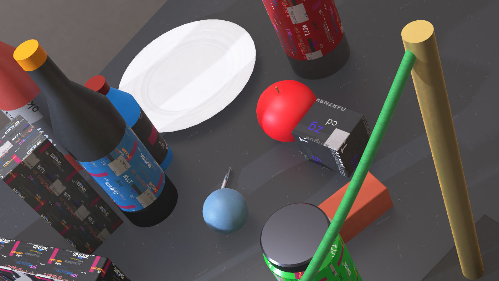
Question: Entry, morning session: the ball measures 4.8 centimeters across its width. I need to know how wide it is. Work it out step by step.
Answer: Physical span = 4.8 cm (from the question)
There's nothing to calculate: the width is 4.8 cm.
